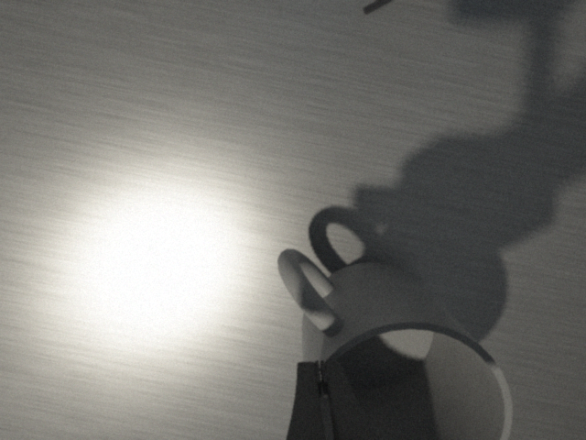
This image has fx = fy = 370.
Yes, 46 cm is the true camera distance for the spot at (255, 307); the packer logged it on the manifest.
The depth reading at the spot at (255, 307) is 46 cm.
